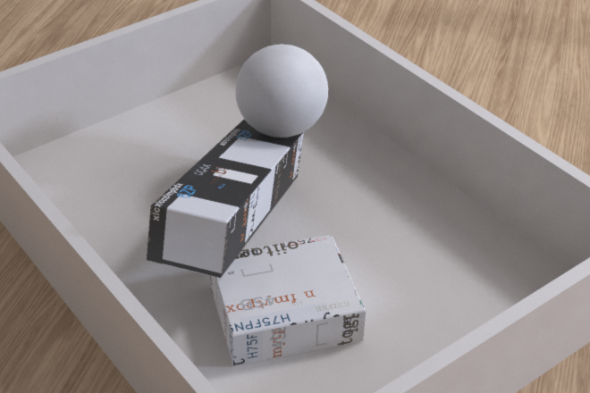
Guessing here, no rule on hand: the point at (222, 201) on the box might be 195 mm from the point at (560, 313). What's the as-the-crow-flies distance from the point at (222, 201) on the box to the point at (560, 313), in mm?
roughly 210 mm

